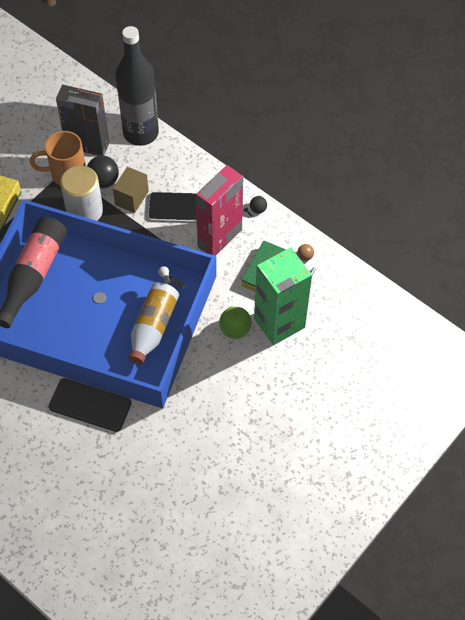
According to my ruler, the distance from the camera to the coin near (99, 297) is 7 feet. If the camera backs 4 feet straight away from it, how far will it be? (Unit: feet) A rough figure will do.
11 feet

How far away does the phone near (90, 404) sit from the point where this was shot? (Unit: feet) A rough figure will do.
7 feet

